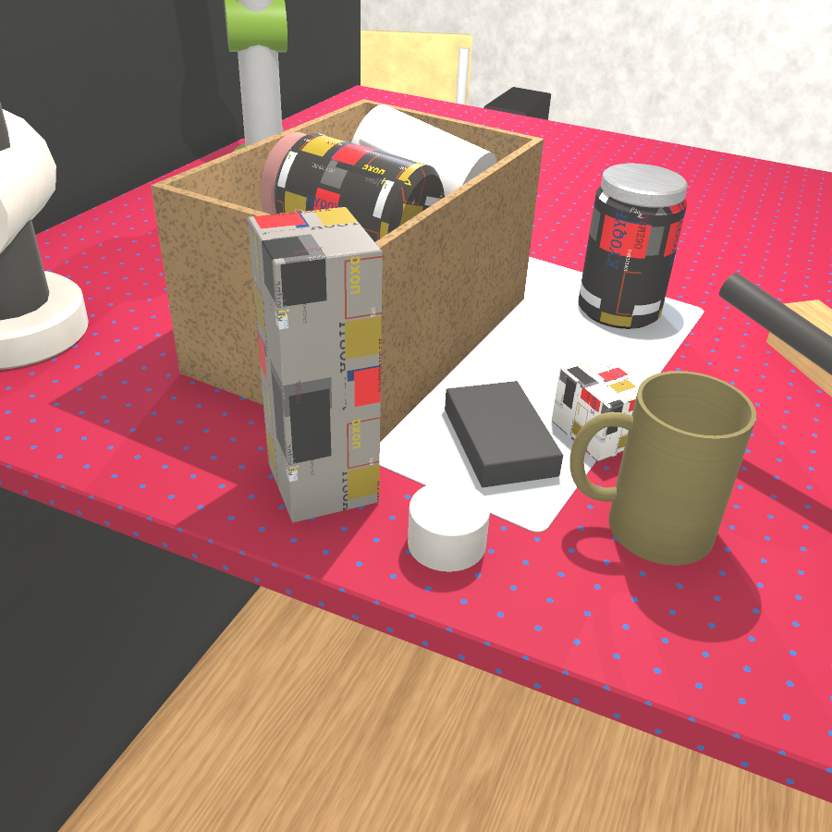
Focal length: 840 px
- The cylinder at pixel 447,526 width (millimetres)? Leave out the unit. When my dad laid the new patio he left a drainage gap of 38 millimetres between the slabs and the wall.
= 52
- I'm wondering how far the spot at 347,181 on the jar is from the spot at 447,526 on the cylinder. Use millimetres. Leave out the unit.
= 288
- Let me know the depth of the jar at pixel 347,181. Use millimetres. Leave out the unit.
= 656
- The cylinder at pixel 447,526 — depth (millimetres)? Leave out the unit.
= 552
